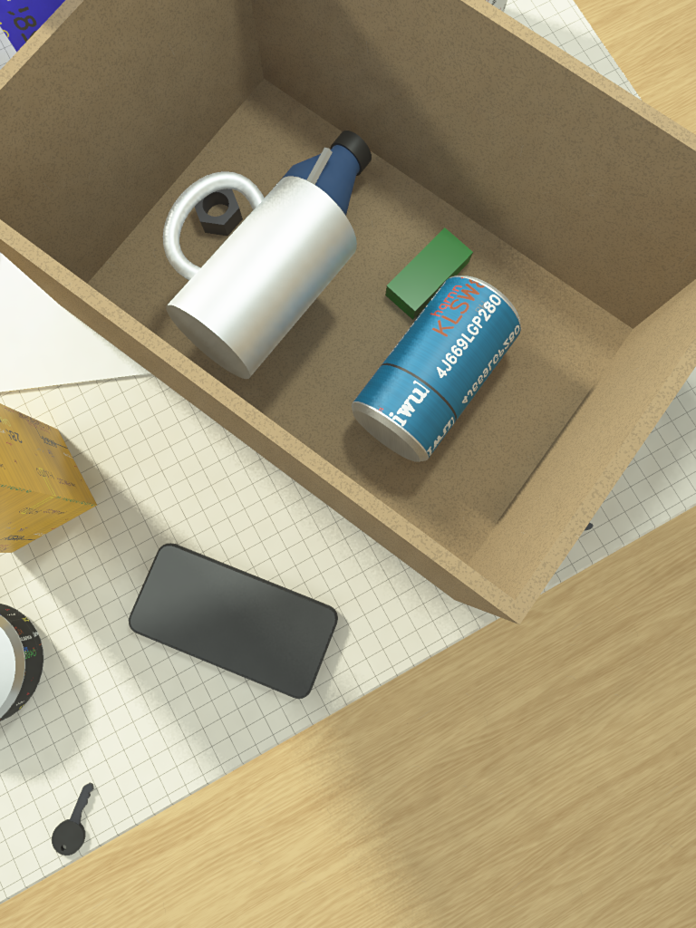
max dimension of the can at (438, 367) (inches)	5.1
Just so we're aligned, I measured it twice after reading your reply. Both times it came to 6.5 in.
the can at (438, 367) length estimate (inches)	6.5
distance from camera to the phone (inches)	22.2
